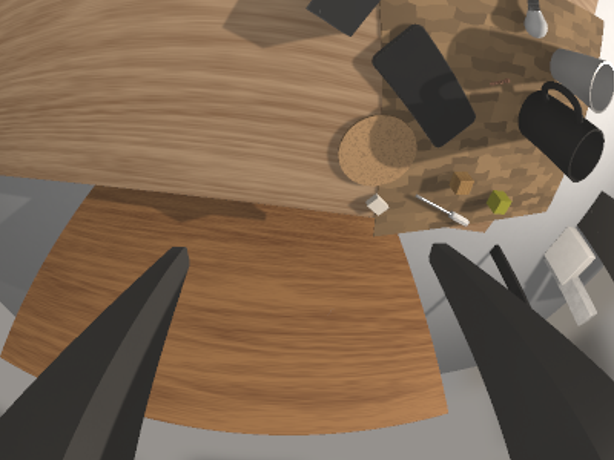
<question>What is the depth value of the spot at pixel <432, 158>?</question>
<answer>32.7 cm</answer>
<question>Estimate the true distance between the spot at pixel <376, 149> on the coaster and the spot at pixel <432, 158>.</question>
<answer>8.2 cm</answer>
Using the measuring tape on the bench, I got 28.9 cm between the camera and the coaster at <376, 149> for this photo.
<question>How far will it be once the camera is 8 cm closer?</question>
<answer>20.9 cm</answer>
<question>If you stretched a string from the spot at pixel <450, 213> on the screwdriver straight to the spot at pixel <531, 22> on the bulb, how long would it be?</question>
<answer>27.6 cm</answer>
